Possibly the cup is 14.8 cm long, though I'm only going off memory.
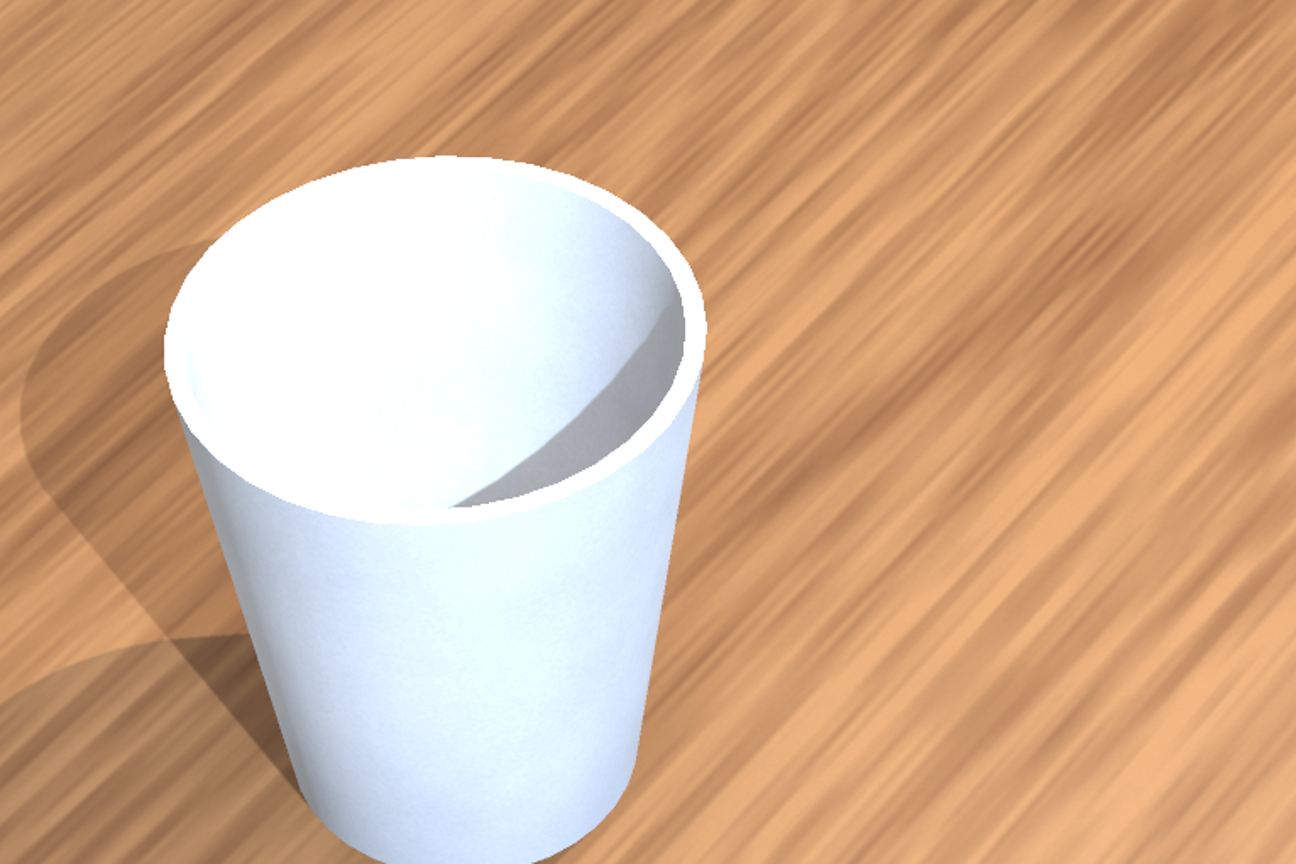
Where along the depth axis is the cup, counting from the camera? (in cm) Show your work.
True size ≈ 11.1 cm
Edge pixels: (378, 165), (593, 828)
Size in pixels = sqrt((593 - 378)^2 + (828 - 165)^2) = 697 px
Focal length ≈ 4190 px
Depth = focal length * true size / size in pixels = 4190 * 11.1 / 697 = 66.7 cm
